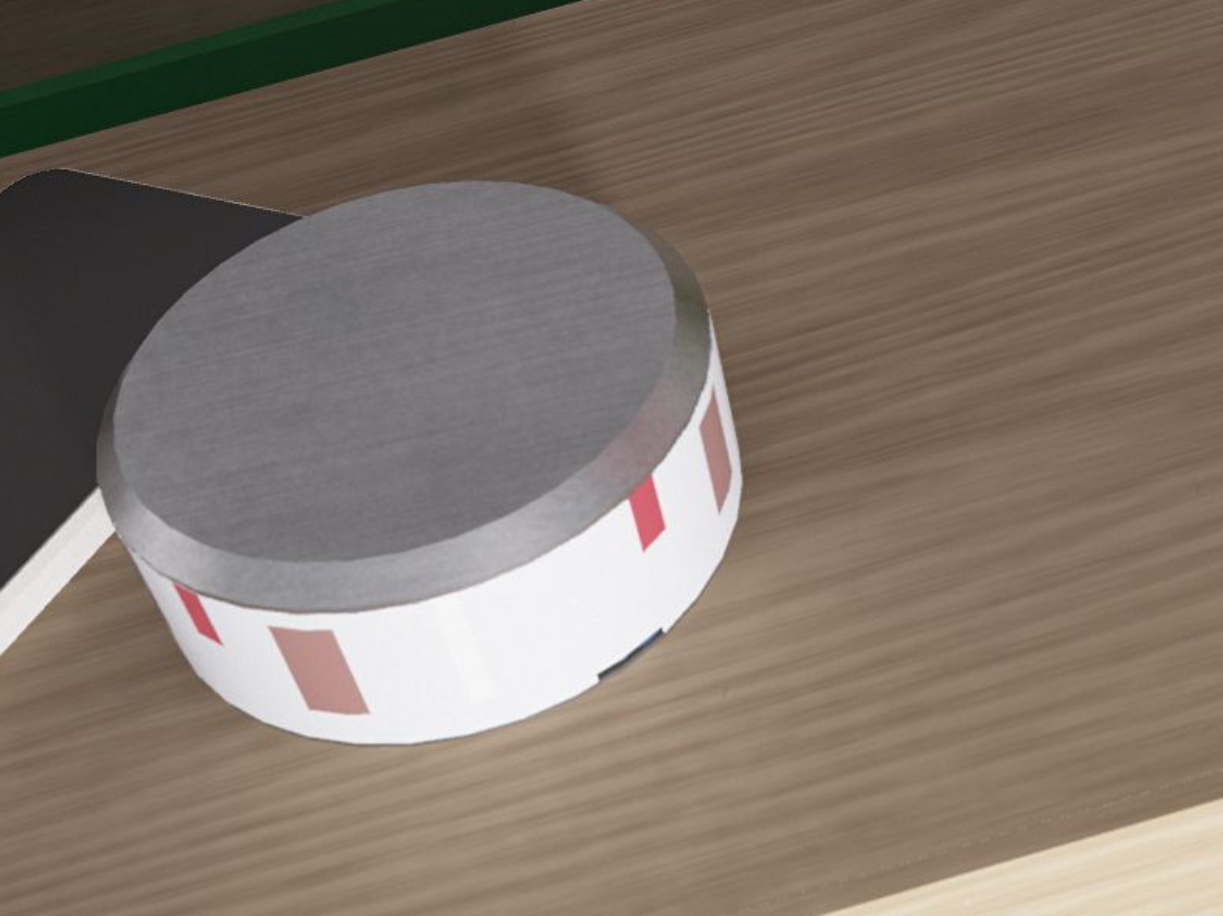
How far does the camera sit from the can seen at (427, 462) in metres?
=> 0.246 metres.
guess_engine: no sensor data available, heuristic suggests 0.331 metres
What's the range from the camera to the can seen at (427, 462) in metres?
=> 0.246 metres.
